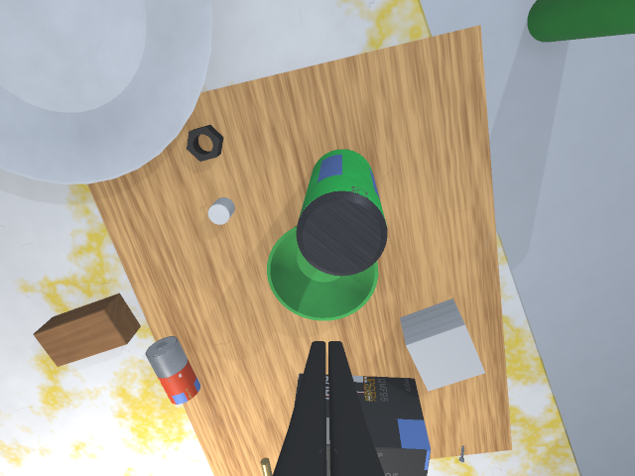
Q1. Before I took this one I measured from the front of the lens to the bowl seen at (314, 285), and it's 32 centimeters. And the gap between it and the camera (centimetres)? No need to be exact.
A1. 32 centimeters from the camera.

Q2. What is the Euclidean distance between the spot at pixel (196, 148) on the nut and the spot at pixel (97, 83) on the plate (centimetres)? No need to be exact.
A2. I get 7 centimeters.

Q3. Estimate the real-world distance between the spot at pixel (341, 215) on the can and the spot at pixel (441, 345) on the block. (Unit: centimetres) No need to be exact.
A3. 16 centimeters

